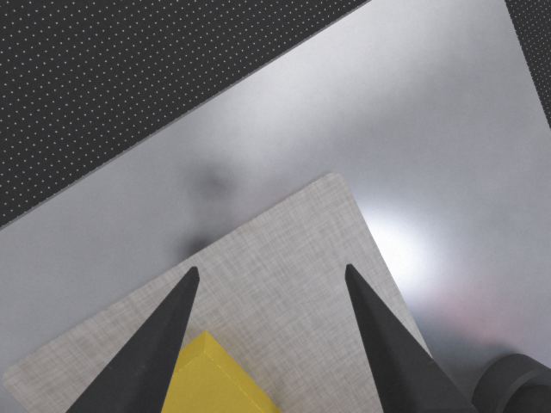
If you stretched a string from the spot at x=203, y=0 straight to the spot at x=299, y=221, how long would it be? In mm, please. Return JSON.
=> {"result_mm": 904}
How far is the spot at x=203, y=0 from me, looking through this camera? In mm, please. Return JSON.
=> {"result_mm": 775}
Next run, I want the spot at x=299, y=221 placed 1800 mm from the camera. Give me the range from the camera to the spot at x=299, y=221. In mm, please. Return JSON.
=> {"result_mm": 180}
